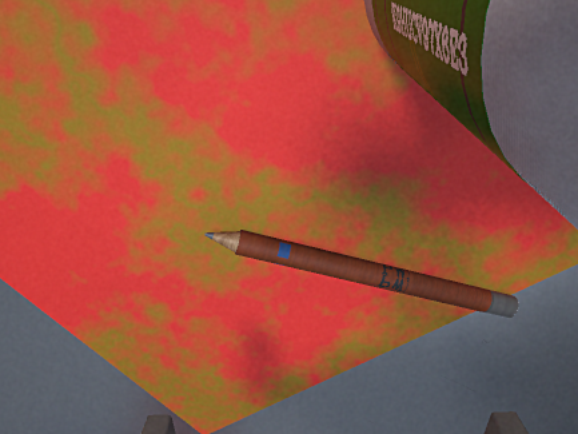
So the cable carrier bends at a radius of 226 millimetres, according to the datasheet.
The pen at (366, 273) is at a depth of 194 millimetres.
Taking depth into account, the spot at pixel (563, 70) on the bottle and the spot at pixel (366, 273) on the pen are 150 millimetres apart.
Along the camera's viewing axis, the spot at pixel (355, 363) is 234 millimetres out.
